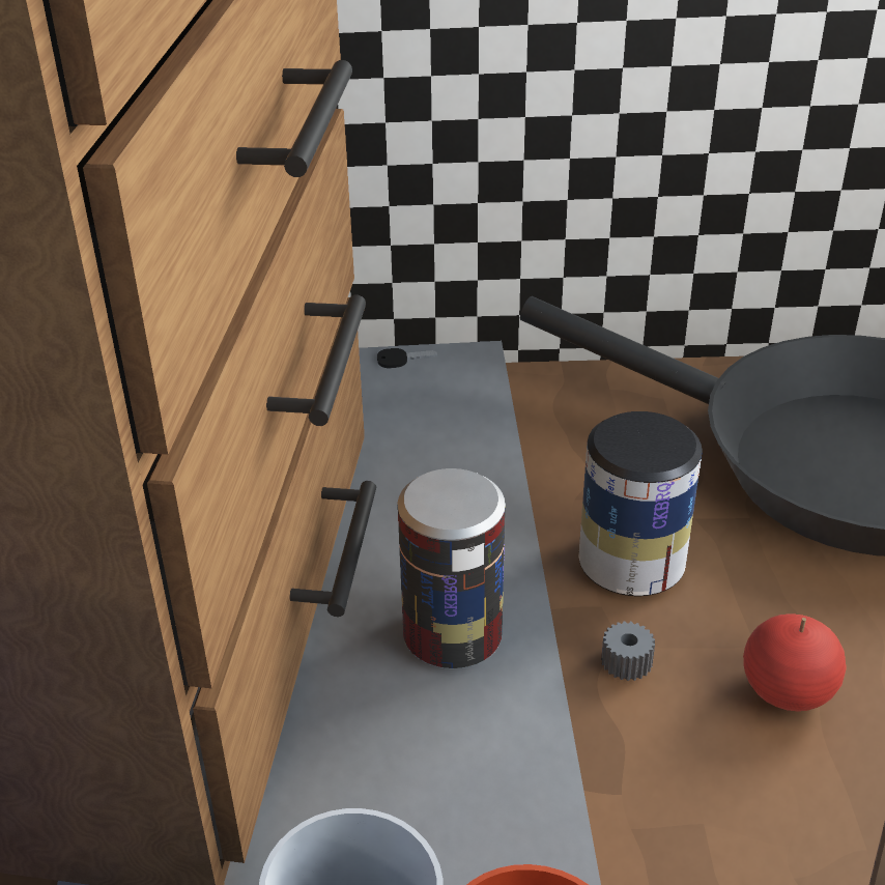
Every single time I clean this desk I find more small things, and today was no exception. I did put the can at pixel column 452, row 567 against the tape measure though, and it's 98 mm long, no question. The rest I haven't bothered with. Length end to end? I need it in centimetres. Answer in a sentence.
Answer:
The longest visible dimension of the can at pixel column 452, row 567 is 9.8 cm.
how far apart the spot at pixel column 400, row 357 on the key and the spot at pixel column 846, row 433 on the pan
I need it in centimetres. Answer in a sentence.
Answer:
Between the spot at pixel column 400, row 357 on the key and the spot at pixel column 846, row 433 on the pan, the distance is 27.6 cm.
